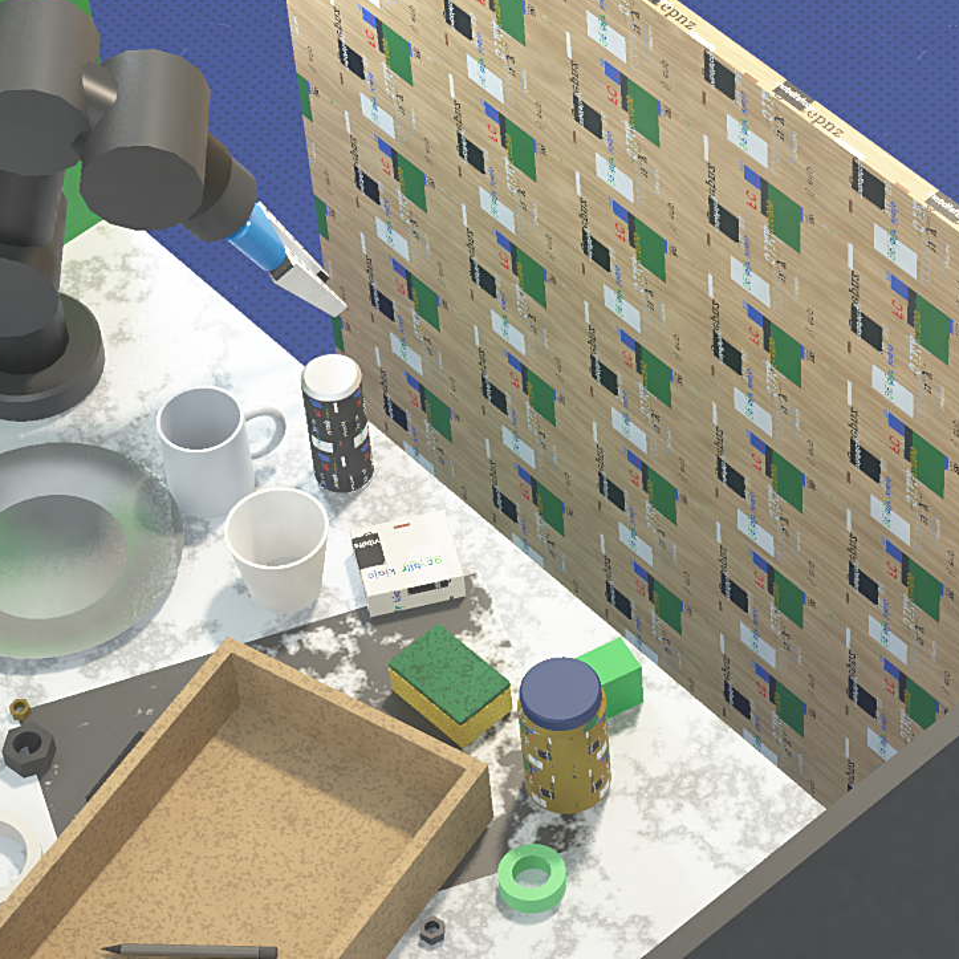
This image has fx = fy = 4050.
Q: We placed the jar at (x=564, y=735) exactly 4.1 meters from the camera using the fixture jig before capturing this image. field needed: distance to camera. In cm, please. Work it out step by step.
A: Distance from the camera = 410.0 cm (from the question)
There's nothing to calculate: the depth is 410.0 cm.
